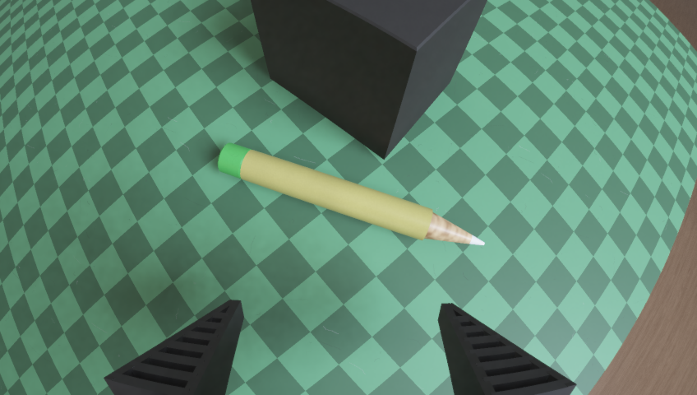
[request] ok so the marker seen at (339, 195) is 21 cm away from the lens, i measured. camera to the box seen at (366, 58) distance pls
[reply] Around 16.1 cm
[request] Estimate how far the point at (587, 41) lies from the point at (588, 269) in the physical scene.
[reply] Around 25.3 cm
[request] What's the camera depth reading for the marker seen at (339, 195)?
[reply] 21 cm
